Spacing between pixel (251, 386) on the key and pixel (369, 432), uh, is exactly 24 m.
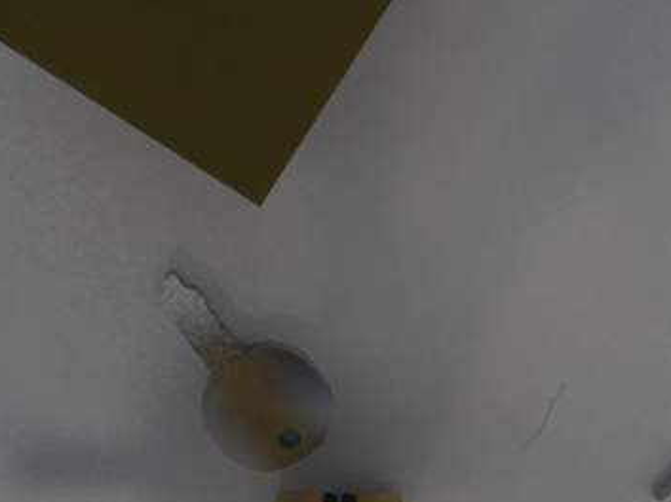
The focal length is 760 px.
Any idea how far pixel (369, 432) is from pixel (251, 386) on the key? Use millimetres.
About 24 mm, going by the photo. Is 24 m a typo?

